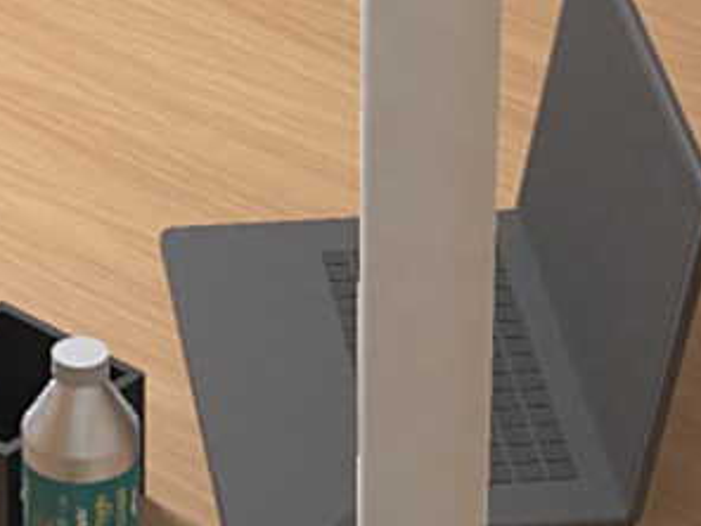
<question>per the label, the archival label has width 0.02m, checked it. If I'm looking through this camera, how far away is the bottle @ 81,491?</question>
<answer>~2.21m</answer>
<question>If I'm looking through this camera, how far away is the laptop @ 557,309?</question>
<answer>~2.51m</answer>
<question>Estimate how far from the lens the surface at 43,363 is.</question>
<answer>~2.37m</answer>
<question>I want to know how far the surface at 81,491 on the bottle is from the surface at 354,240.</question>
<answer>~0.43m</answer>
